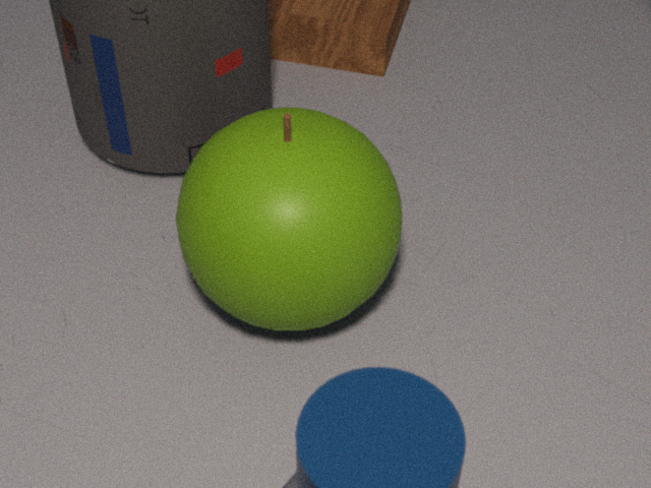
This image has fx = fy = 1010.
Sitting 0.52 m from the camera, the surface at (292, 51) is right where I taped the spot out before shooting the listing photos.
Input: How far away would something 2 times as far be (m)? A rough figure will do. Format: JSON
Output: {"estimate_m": 1.04}
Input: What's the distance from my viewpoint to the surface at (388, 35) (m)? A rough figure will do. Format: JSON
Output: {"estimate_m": 0.5}
